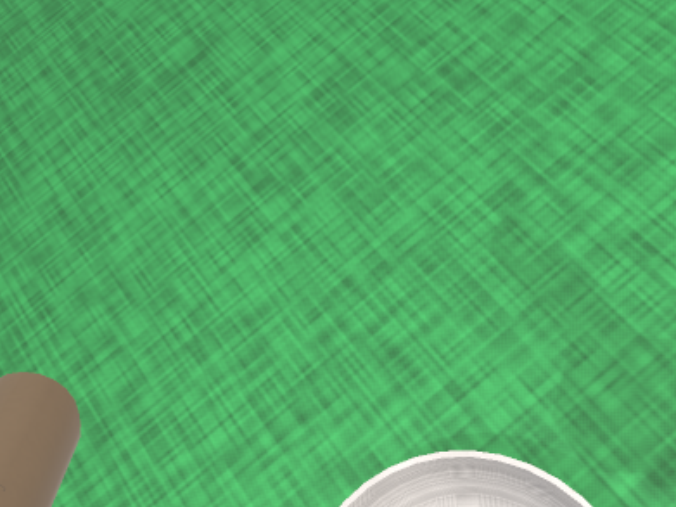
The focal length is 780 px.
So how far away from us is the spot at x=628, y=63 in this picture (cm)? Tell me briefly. The z-distance from the camera to the spot at x=628, y=63 is 50.6 cm.
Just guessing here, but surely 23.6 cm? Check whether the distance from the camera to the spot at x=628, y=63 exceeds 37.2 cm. Yes
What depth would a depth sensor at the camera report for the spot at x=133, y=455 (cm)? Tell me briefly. The spot at x=133, y=455 sits 48.3 cm from the camera.
